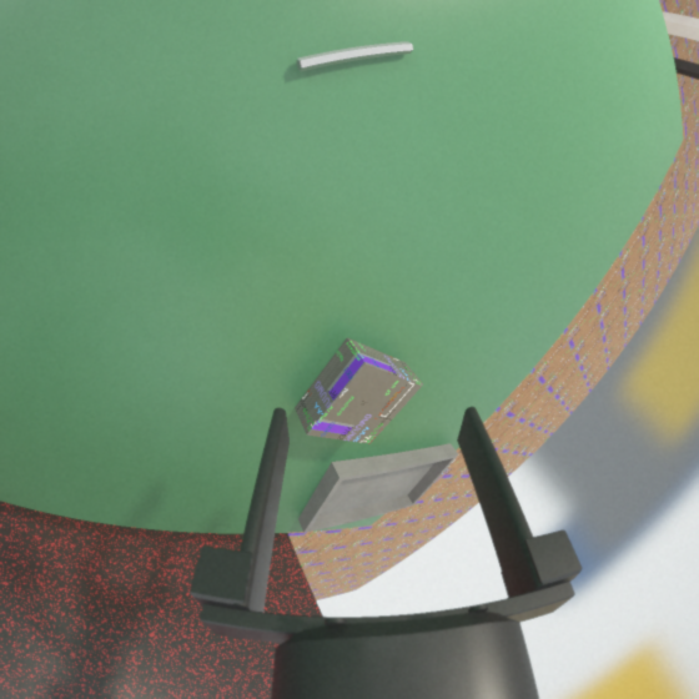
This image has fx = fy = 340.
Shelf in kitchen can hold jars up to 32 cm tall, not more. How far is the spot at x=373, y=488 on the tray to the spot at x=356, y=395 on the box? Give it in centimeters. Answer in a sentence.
I get 25.1 cm.
